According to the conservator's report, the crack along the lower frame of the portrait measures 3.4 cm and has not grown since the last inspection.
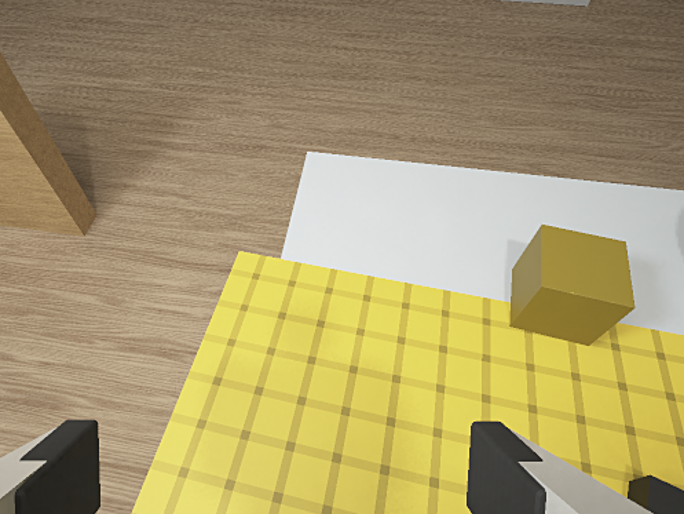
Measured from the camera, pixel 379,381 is 31 cm away.
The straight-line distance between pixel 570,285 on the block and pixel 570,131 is 154.2 cm.
